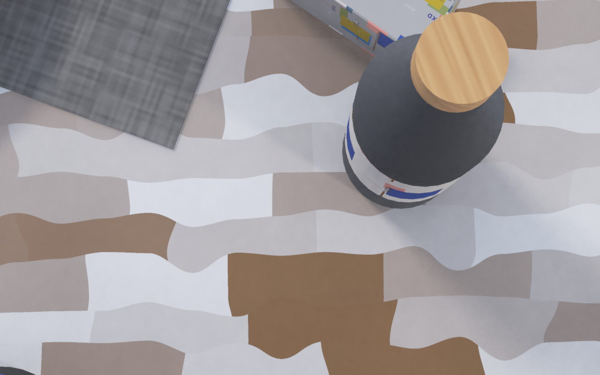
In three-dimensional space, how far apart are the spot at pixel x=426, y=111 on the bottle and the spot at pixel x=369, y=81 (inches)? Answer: 2.3 in
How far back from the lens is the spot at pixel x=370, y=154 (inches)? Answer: 18.4 in
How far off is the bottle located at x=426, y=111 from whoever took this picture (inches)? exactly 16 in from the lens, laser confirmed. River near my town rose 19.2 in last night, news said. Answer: 16 in
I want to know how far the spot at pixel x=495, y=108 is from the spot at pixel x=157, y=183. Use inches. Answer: 8.7 in
